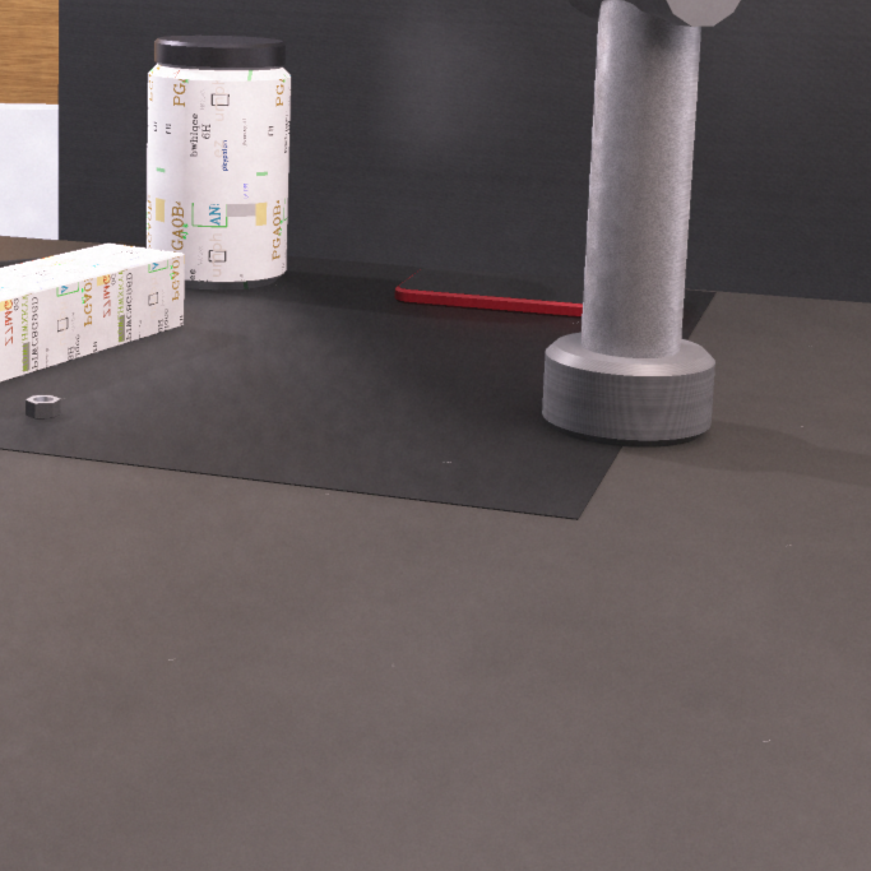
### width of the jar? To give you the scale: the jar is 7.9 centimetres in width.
7.9 centimetres

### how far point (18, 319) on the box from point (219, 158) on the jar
23 centimetres

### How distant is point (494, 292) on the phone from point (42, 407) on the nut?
33.4 centimetres

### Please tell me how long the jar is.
14.2 centimetres

